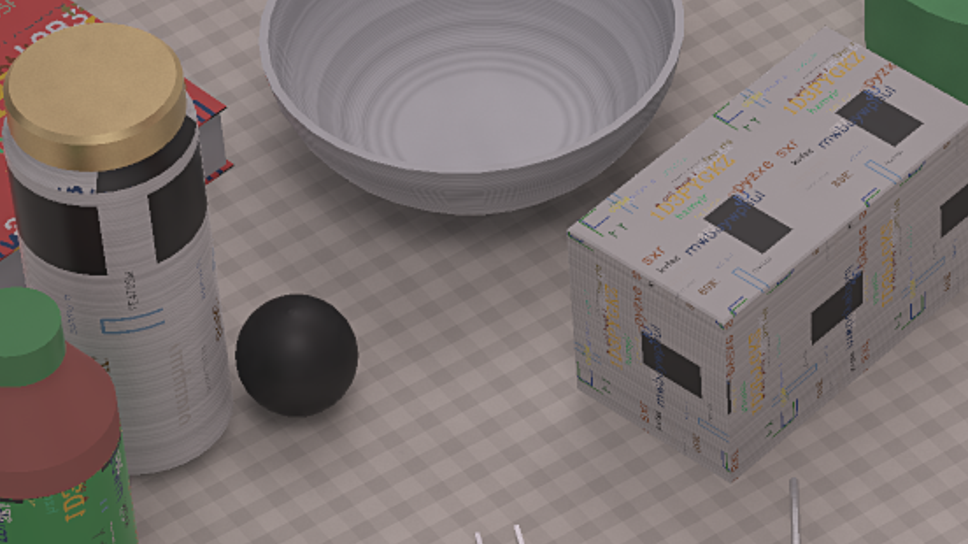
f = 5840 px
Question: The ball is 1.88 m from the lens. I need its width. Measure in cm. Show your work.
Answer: Distance from the camera ≈ 188.0 cm (given)
Endpoints: (253, 312), (339, 398)
Size in pixels = √((339 − 253)² + (398 − 312)²) = 122 px
True size = distance from the camera × size in pixels ÷ focal length = 188.0 × 122 ÷ 5840 = 3.9 cm
